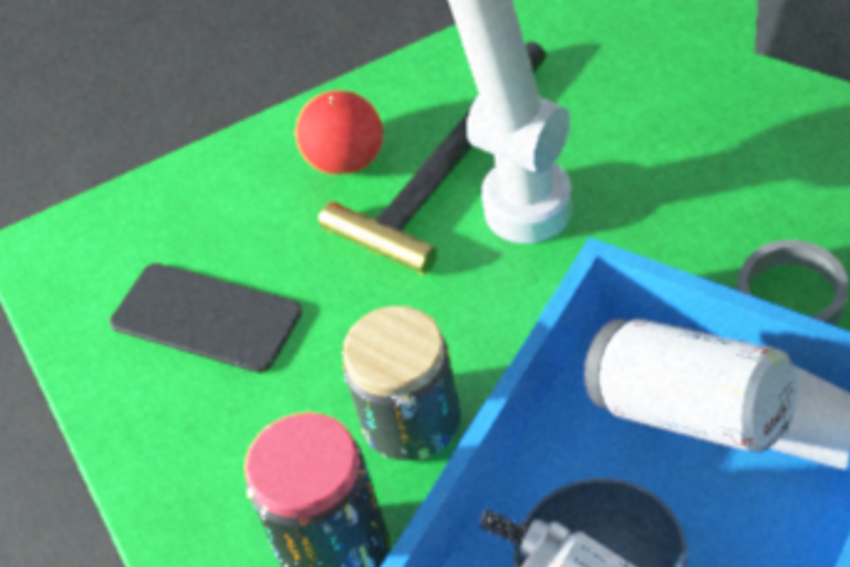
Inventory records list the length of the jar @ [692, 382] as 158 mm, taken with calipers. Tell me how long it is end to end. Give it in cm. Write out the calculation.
Actual span = 15.8 cm (given)
There's nothing to calculate: the length is 15.8 cm.
